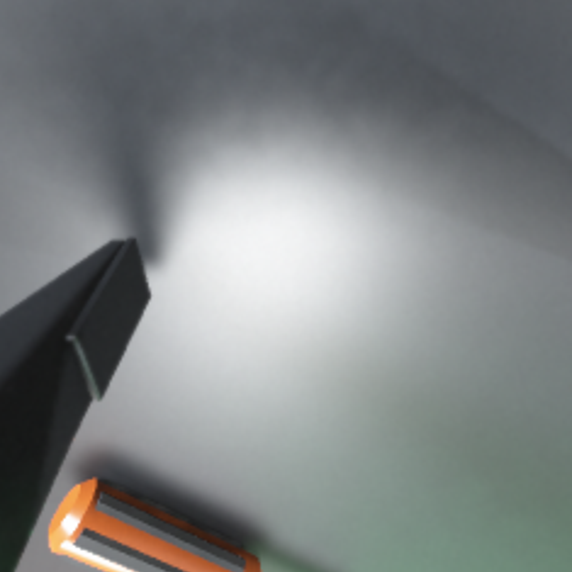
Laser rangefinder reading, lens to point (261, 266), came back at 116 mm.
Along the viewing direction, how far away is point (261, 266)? 116 mm.
